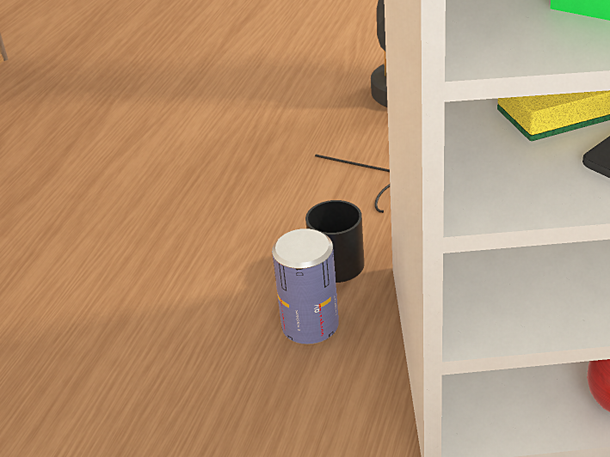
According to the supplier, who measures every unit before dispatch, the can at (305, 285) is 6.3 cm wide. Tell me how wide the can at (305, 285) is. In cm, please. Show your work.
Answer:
Actual size = 6.3 cm (given)
No estimate is needed, so the answer is 6.3 cm.
